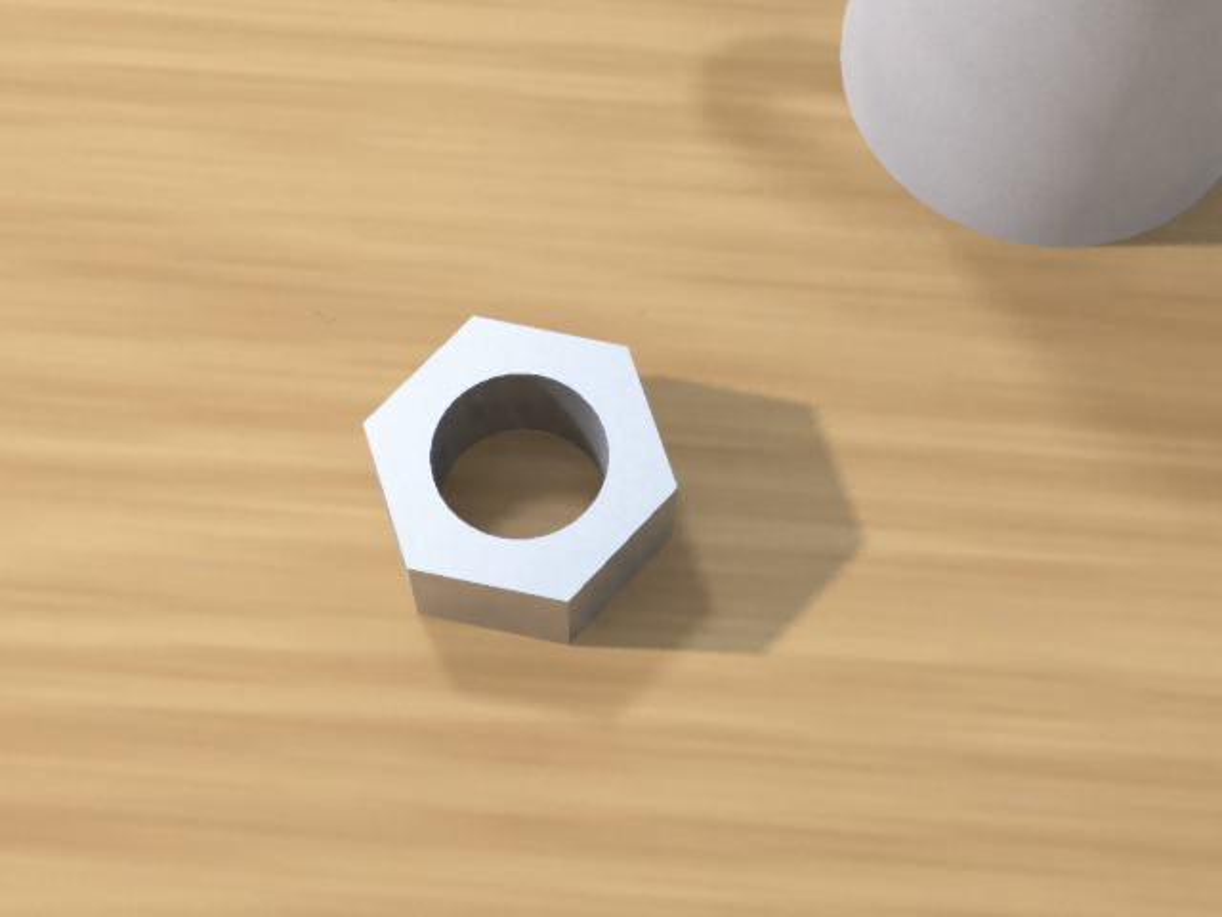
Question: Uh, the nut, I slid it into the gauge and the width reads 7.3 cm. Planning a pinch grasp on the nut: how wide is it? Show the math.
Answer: Real span = 7.3 cm (given)
There's nothing to calculate: the width is 7.3 cm.
